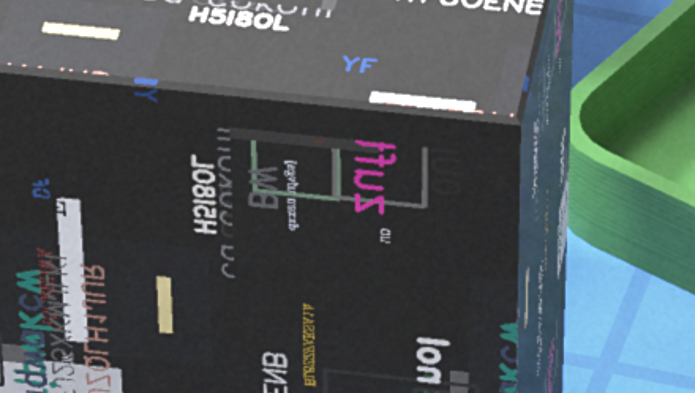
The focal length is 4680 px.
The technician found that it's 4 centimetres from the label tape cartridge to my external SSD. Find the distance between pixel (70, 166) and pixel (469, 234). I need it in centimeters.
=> 5.5 centimeters
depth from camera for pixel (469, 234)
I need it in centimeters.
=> 62.7 centimeters
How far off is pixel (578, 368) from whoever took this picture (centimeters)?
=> 79.1 centimeters
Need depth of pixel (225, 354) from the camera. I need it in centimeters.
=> 64.8 centimeters
